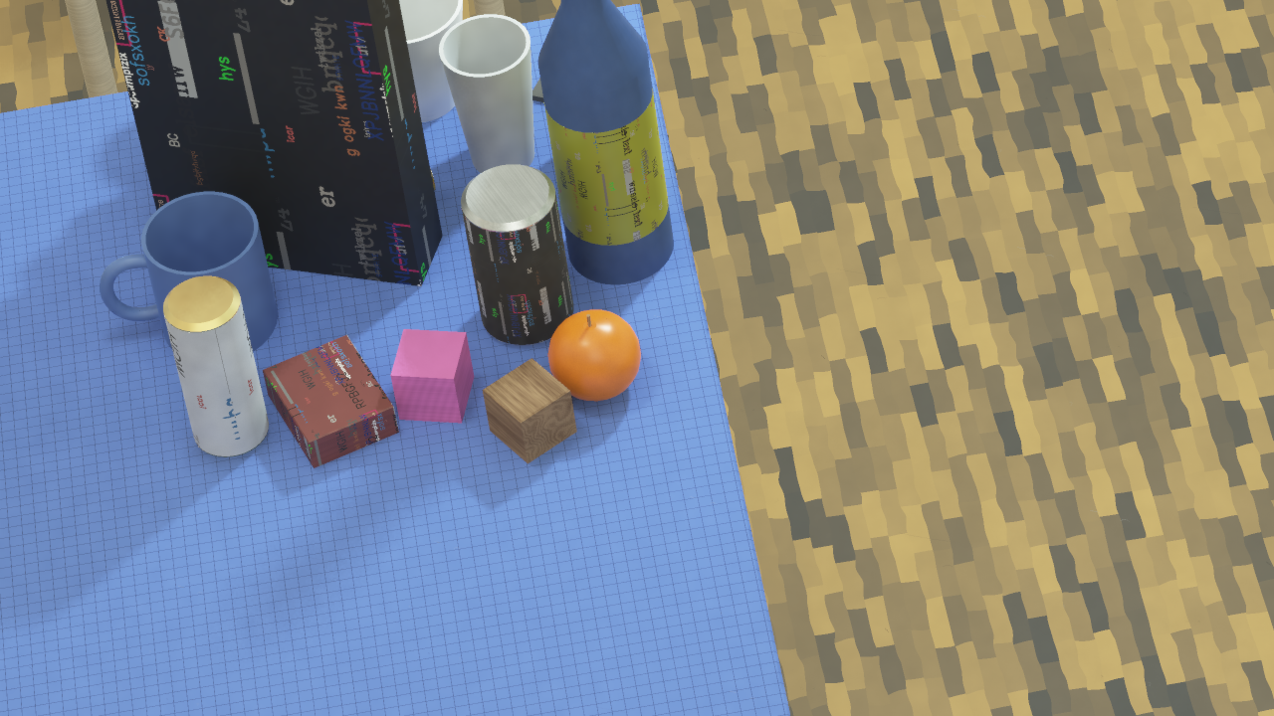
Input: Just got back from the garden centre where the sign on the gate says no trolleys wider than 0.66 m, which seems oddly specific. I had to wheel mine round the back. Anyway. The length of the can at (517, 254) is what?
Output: 0.13 m.
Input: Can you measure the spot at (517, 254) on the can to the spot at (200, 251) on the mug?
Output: 0.26 m.
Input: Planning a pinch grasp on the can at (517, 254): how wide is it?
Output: 0.07 m.
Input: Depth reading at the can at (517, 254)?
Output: 3.51 m.
